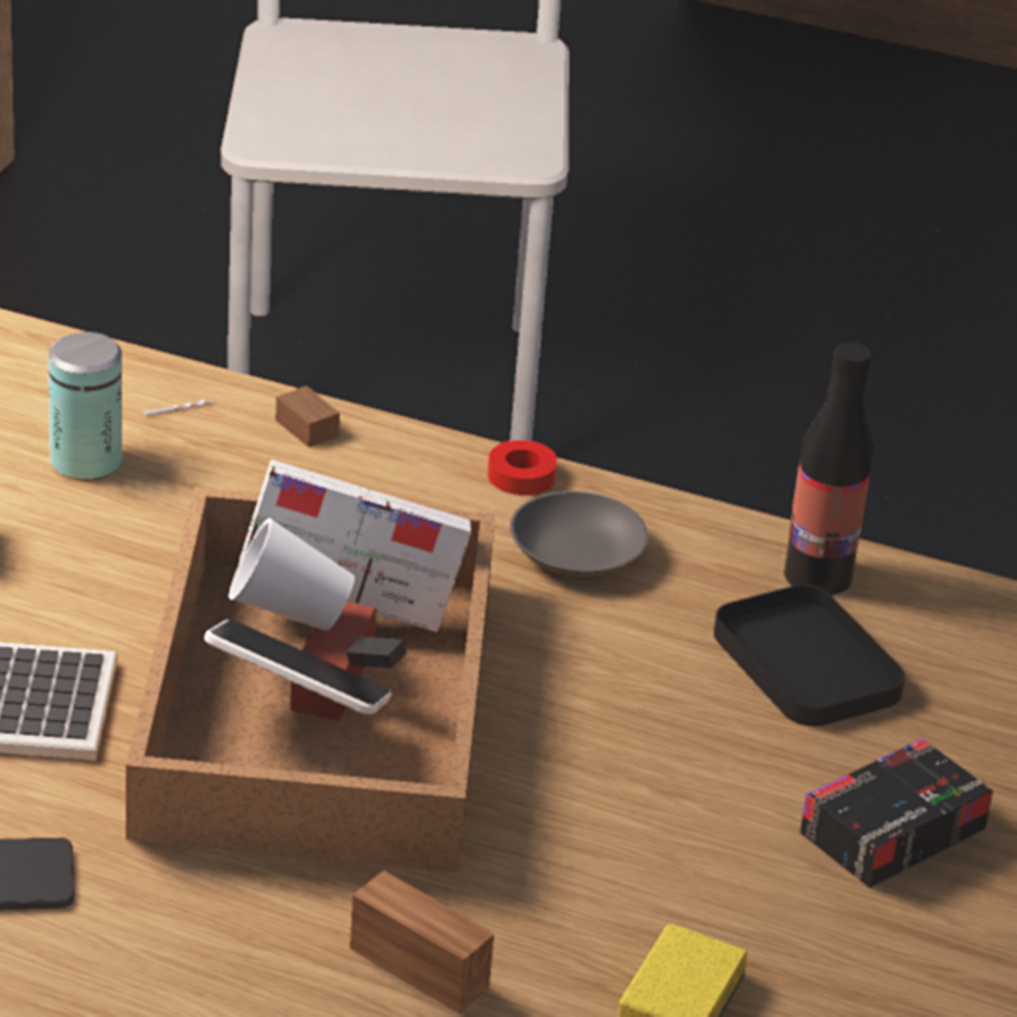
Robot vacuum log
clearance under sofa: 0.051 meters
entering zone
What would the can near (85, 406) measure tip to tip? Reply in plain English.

About 0.13 meters.

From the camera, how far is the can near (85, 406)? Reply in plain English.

2.82 meters.

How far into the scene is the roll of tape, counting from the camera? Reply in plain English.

That's 2.9 meters.

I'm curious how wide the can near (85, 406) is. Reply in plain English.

About 0.06 meters.

